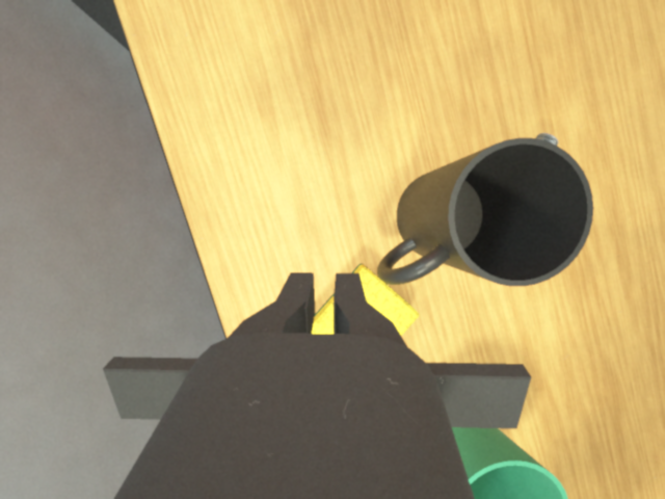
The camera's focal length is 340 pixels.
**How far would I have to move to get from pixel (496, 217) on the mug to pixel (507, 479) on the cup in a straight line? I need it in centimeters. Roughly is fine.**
20

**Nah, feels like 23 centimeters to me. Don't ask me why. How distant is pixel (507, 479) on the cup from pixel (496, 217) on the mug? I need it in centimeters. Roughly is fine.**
20

